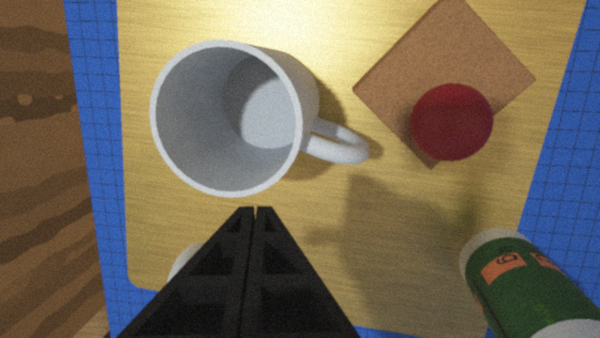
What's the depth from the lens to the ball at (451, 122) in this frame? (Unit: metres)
0.169

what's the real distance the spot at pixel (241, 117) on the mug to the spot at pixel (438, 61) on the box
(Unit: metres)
0.137

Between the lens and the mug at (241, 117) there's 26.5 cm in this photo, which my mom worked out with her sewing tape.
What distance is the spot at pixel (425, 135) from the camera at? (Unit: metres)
0.179

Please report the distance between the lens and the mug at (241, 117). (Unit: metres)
0.265

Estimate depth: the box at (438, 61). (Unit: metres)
0.199

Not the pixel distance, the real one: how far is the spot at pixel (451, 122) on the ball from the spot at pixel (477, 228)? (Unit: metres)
0.134

